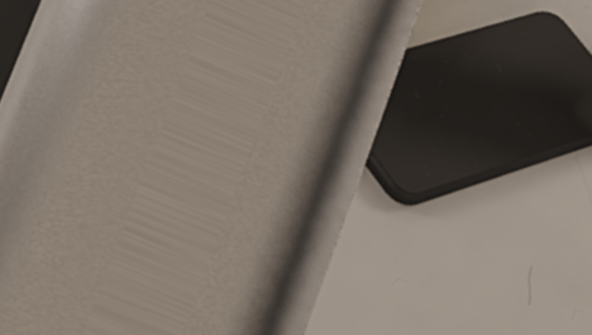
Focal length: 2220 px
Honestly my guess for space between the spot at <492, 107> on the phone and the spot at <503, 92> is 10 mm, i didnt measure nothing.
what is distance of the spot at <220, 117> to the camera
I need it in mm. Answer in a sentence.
Seen from the camera, the spot at <220, 117> lies at a depth of 361 mm.
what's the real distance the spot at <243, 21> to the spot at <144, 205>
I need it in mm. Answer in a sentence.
The 3D distance between the spot at <243, 21> and the spot at <144, 205> comes to 36 mm.
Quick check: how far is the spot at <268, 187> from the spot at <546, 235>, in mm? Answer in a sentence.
Measured point to point, the spot at <268, 187> and the spot at <546, 235> are 654 mm apart.
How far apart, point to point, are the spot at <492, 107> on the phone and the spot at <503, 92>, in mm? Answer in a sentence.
From the spot at <492, 107> on the phone to the spot at <503, 92> it is 13 mm.
